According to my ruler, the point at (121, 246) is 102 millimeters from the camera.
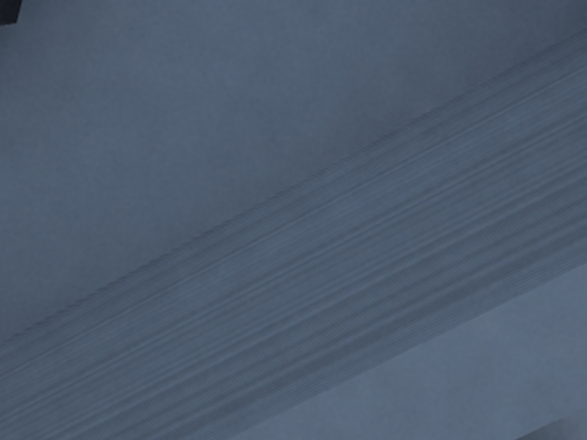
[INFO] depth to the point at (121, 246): 102 millimeters
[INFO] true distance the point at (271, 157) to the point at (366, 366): 67 millimeters
